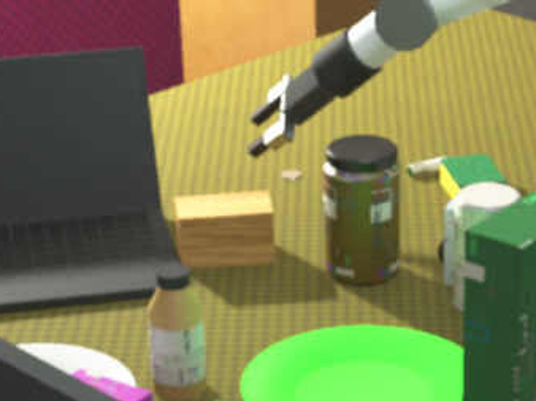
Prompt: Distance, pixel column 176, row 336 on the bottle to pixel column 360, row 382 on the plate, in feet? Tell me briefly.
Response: About 0.6 ft, straight-line.

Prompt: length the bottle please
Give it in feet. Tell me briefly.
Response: Maybe 0.4 ft.

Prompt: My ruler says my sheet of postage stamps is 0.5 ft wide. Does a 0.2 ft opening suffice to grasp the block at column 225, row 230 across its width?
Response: no

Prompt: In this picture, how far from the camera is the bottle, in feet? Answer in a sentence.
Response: It's 5.9 ft away.

